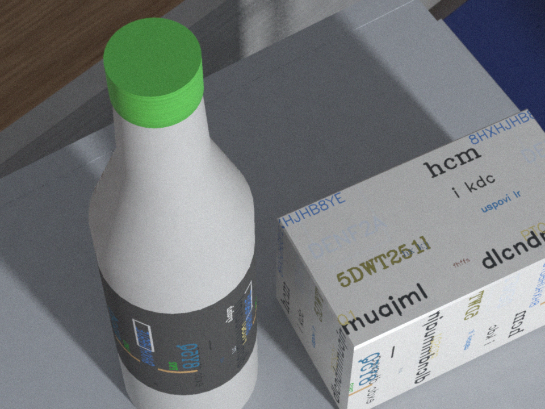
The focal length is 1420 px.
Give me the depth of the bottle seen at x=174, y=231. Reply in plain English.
The distance from the camera to the bottle seen at x=174, y=231 is 0.483 meters.
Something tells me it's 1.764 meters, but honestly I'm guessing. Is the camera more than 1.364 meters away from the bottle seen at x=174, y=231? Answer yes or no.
No
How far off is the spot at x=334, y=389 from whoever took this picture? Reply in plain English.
The spot at x=334, y=389 has a depth from the camera of 0.615 meters.
